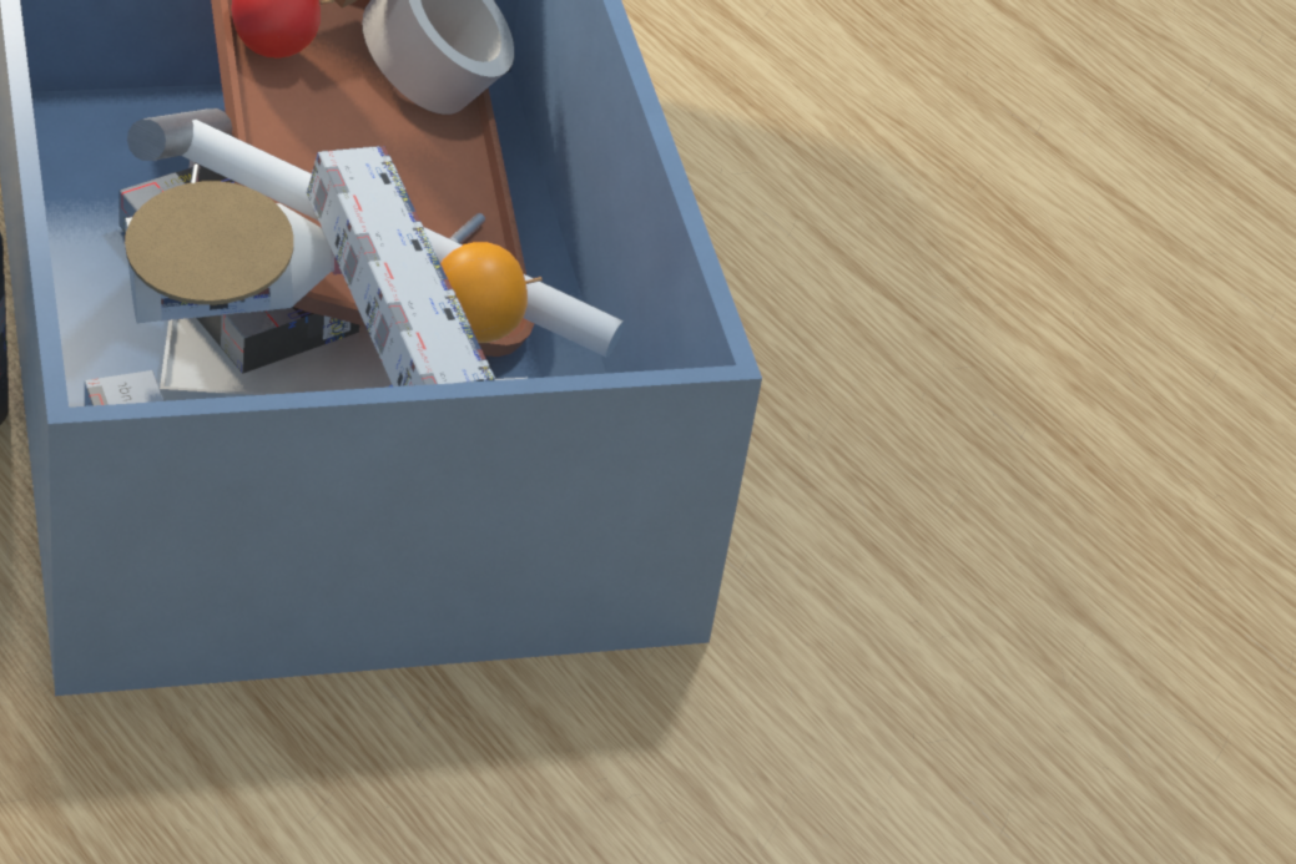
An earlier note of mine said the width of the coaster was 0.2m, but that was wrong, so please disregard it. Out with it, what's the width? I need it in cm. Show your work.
Distance from the camera ≈ 179.0 cm
Edges: (126, 236), (292, 249)
Apparent size = √((292 - 126)² + (249 - 236)²) = 167 px
Focal length ≈ 2920 px
Physical size = distance from the camera × apparent size / focal length = 179.0 × 167 / 2920 = 10.2 cm
